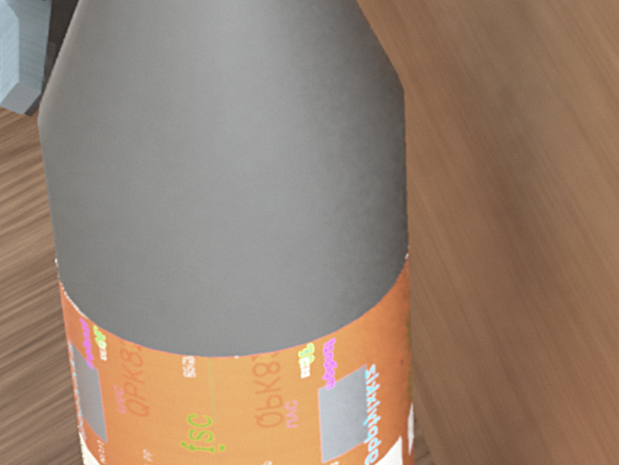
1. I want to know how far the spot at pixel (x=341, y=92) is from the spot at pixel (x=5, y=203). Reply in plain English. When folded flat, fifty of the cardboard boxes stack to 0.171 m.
I get 0.338 m.
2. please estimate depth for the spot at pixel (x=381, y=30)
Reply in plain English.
Roughly 0.643 m from the viewpoint.
